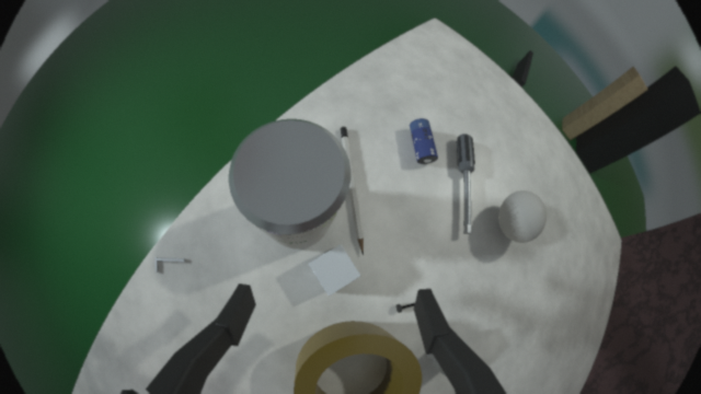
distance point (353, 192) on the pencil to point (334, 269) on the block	8.4cm
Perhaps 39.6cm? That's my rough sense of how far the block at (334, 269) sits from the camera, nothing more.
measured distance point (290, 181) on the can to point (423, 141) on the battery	18.8cm
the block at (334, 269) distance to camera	19.2cm
